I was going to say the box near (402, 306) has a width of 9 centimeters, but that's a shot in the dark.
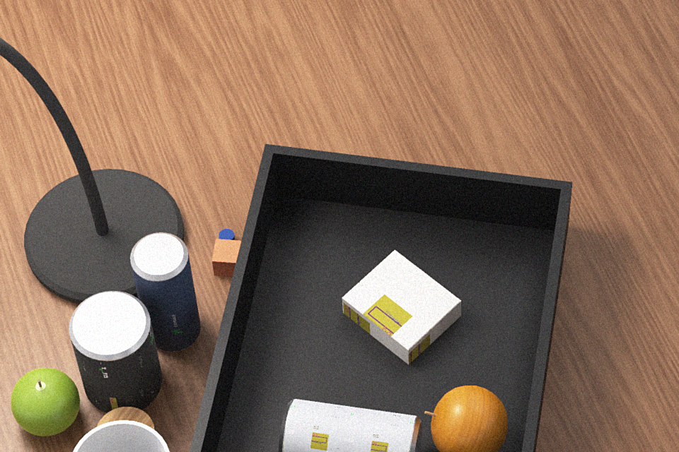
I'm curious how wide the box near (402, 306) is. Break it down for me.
Depth ≈ 204.0 cm
Edge pixels: (365, 277), (438, 335)
Apparent span = √((438 − 365)² + (335 − 277)²) = 93 px
Focal length ≈ 2150 px
Actual span = depth × apparent span ÷ focal length = 204.0 × 93 ÷ 2150 = 8.8 cm
